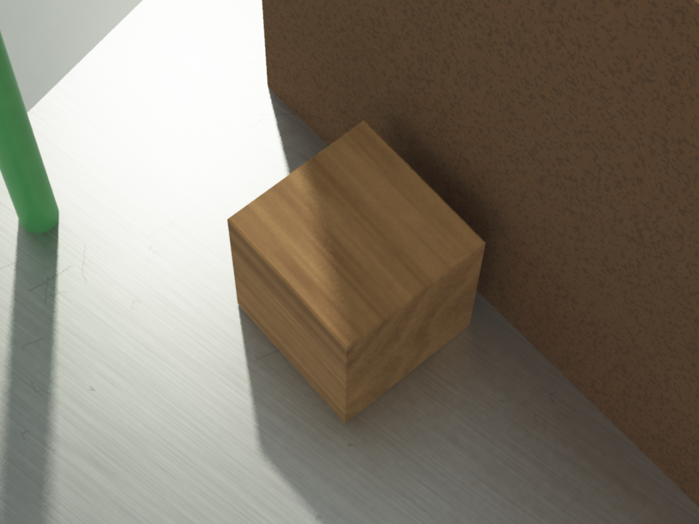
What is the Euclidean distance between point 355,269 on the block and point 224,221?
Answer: My estimate is 74 mm.
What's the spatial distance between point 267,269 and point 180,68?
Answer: roughly 105 mm
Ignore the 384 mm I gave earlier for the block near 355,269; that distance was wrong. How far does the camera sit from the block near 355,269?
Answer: It's 380 mm away.
